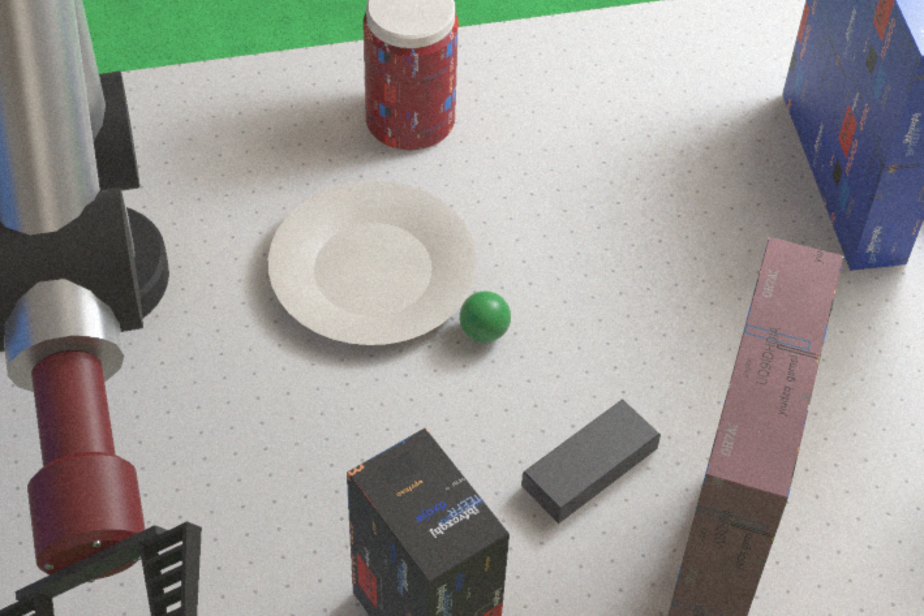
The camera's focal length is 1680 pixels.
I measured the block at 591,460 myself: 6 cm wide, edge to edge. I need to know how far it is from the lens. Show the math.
True size = 6.0 cm (given)
Edge pixels: (572, 436), (609, 485)
Size in pixels = √((609 - 572)² + (485 - 436)²) = 61 px
Depth = focal length × true size / size in pixels = 1680 × 6.0 / 61 = 165.2 cm
